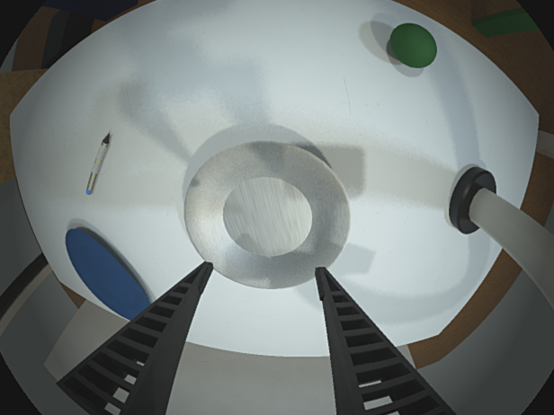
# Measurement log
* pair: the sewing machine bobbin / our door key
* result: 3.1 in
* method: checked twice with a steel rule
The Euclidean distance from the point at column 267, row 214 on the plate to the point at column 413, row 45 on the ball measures 7.8 in.
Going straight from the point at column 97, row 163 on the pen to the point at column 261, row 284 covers 9.9 in.
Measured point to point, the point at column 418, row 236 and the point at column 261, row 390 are 21.1 in apart.
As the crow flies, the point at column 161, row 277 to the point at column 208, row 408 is 16.4 in.
